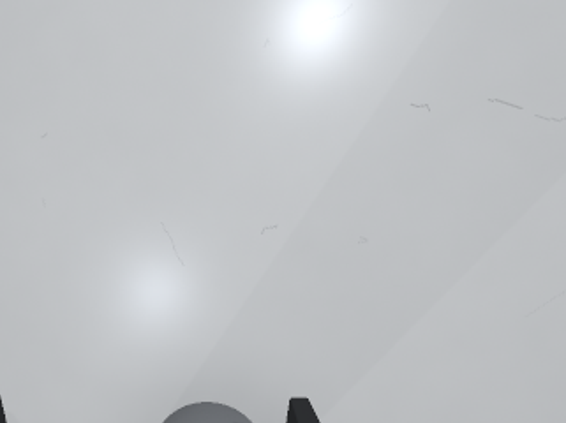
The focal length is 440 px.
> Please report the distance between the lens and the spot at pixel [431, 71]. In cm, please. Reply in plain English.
20.9 centimetres or so.
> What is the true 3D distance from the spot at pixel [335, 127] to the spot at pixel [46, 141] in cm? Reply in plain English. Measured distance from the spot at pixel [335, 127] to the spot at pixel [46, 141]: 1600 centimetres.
Roughly 12.4 centimetres. The 1600 centimetres figure must have the wrong number or unit.
